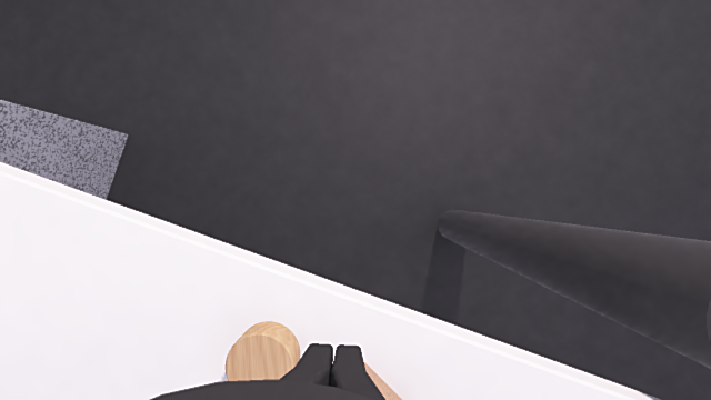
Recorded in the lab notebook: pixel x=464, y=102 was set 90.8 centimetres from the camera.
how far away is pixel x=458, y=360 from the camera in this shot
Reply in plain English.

Seen from the camera, pixel x=458, y=360 lies at a depth of 20.8 centimetres.

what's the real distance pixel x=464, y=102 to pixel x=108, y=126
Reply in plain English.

The vector from pixel x=464, y=102 to pixel x=108, y=126 has a length of 83.8 centimetres.

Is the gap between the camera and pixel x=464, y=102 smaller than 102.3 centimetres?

Yep

